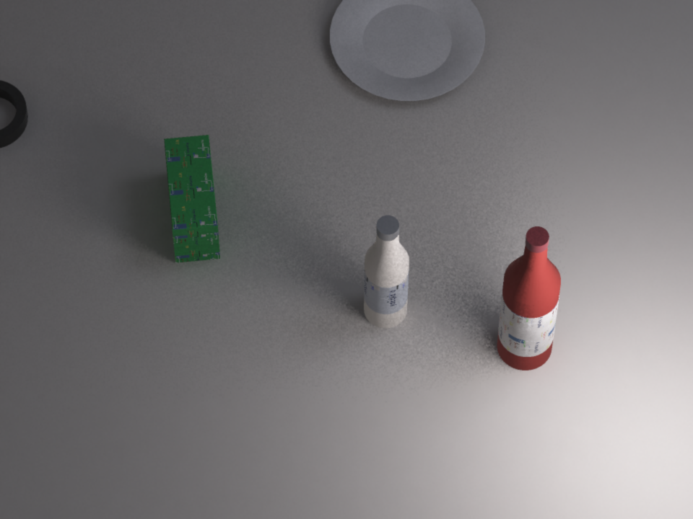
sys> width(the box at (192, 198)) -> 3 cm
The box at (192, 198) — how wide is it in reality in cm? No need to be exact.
3 cm
